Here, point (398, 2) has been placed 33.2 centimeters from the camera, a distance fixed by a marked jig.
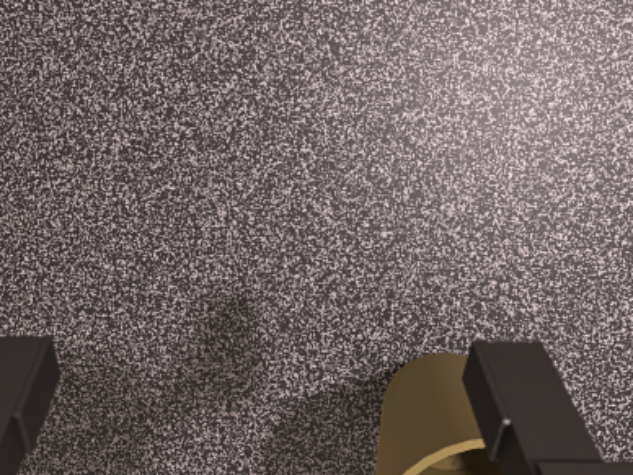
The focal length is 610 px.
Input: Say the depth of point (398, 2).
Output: 33.2 centimeters
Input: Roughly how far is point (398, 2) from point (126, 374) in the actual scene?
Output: 27 centimeters
